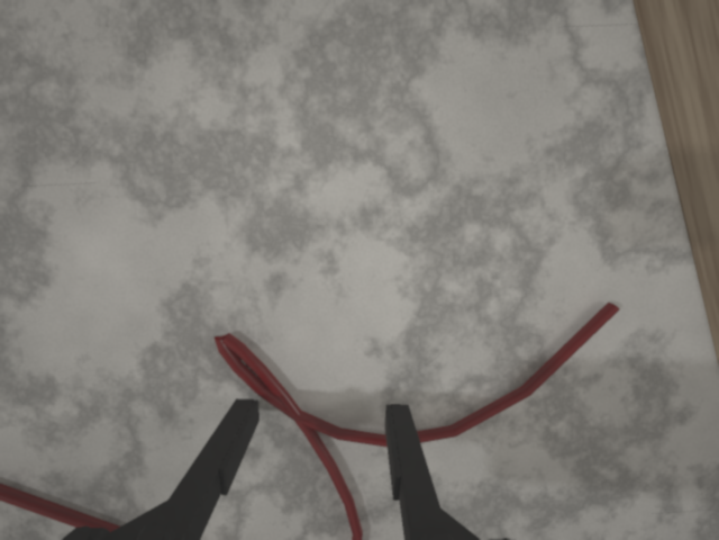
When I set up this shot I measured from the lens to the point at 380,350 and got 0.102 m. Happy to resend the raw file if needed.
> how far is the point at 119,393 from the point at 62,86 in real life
It comes to 0.099 m.
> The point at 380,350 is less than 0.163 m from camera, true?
Yes
